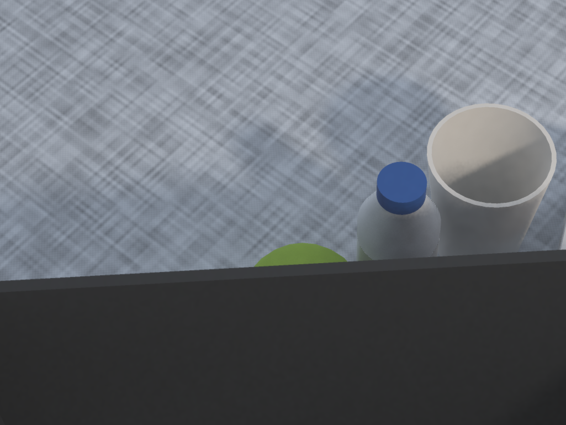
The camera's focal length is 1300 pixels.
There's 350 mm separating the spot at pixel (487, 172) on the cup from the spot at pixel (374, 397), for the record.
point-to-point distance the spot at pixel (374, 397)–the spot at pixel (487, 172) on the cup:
350 mm
